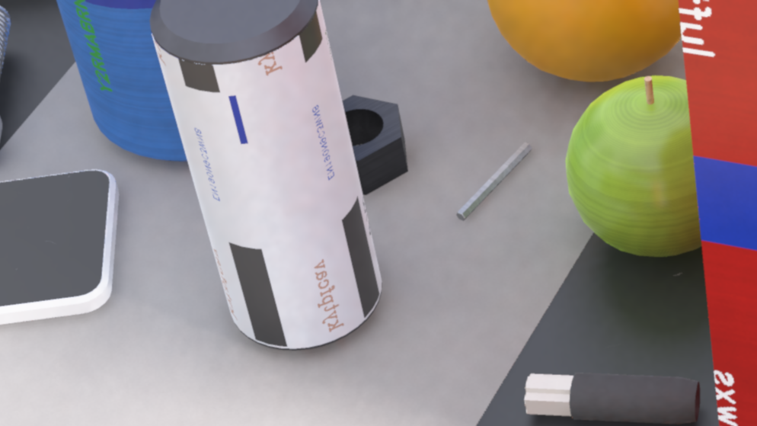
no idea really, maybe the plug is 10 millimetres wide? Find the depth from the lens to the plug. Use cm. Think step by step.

True span ≈ 1.5 cm
Edge pixels: (611, 421), (613, 374)
Span in pixels = √((613 - 611)² + (421 - 374)²) = 47 px
Focal length ≈ 2520 px
Depth = focal length × true span / span in pixels = 2520 × 1.5 / 47 = 80.4 cm
